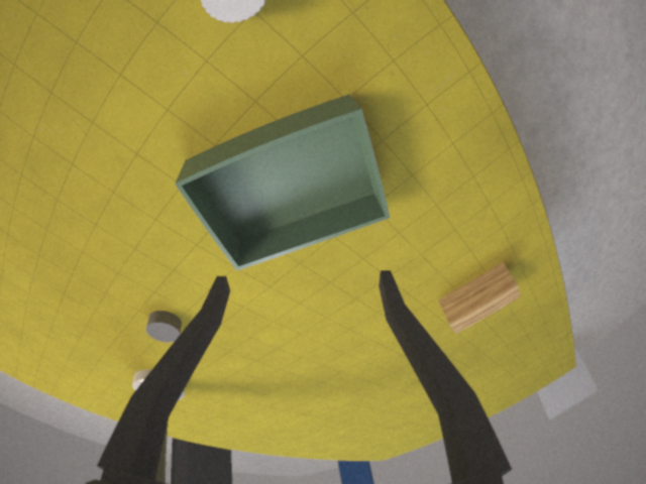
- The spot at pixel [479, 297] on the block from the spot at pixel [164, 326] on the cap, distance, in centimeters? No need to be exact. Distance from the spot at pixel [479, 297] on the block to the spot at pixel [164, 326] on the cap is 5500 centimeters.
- Roughly 38 centimeters. The 5500 centimeters figure must have the wrong number or unit.
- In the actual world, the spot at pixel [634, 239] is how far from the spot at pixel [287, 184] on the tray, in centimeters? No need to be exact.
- 264 centimeters
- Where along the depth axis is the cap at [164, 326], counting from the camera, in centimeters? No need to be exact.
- 34 centimeters
